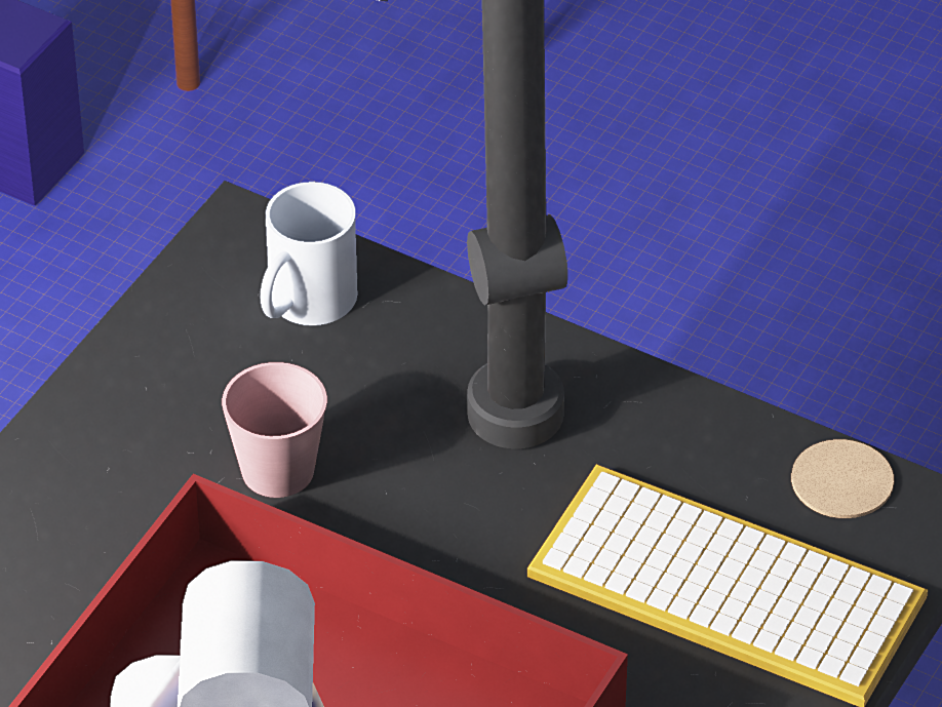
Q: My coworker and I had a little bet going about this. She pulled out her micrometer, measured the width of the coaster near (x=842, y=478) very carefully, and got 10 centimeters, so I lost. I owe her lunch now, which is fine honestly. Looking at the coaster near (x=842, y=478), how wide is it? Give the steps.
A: True size = 10.0 cm (as stated)
So the width is 10.0 cm.
